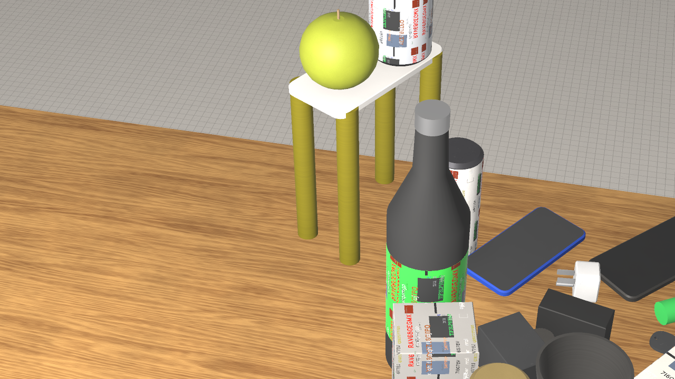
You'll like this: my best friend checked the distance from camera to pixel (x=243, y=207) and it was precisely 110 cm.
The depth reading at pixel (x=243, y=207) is 110 cm.
